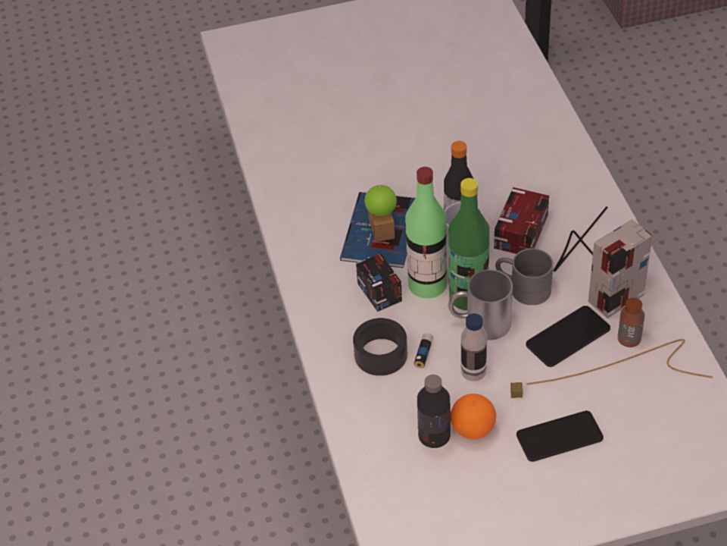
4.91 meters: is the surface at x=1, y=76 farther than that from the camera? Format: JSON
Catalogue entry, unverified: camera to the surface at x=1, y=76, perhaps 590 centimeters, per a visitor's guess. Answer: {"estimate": false}
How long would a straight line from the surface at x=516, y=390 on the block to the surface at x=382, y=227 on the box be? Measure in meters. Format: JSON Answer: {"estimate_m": 0.46}
